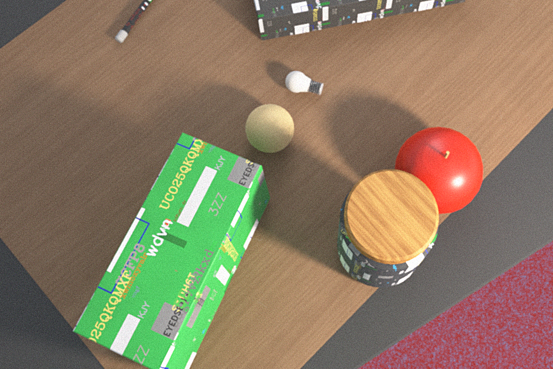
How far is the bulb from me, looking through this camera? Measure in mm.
586 millimeters
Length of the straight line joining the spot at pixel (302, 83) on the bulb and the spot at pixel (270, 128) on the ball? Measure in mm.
65 millimeters
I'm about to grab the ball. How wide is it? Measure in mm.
42 millimeters
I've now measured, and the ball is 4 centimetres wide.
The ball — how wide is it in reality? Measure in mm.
40 millimeters
